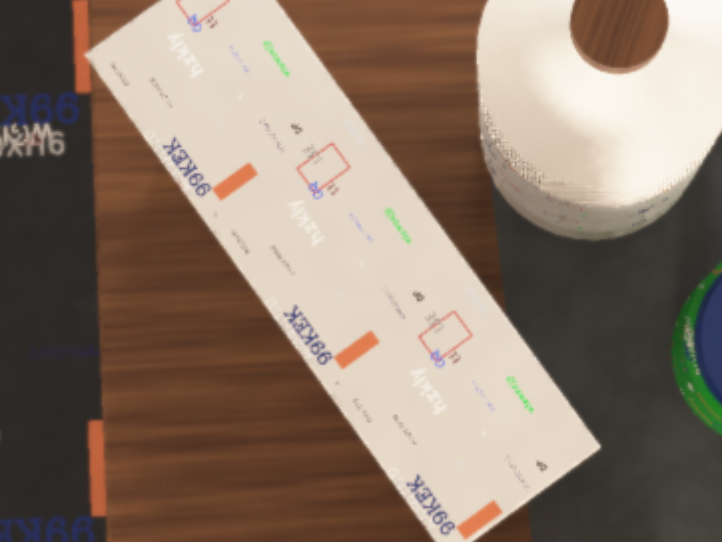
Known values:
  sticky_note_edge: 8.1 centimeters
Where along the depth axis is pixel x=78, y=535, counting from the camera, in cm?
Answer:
About 228.9 centimeters from the camera.
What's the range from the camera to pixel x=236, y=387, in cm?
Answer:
Its depth is about 134.5 centimeters.
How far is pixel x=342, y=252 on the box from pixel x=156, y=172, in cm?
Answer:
29.4 centimeters
